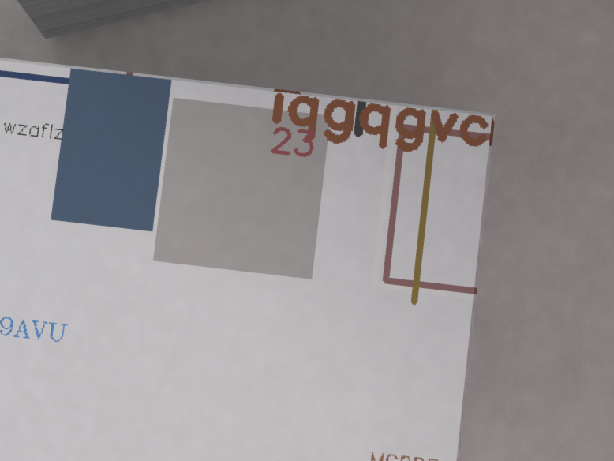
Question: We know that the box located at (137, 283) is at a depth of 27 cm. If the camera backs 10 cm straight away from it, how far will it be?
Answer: 37 cm

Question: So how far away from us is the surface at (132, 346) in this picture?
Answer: 26.8 cm

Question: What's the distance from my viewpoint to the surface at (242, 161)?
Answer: 27.3 cm

